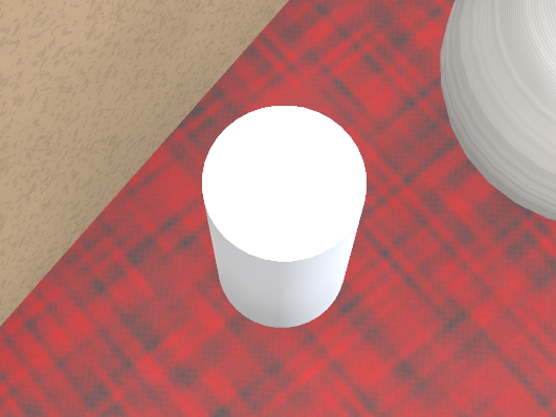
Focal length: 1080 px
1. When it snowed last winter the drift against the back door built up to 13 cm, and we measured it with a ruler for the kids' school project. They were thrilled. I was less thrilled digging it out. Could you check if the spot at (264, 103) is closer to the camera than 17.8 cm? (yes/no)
no
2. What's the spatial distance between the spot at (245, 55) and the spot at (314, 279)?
approx. 8.5 cm
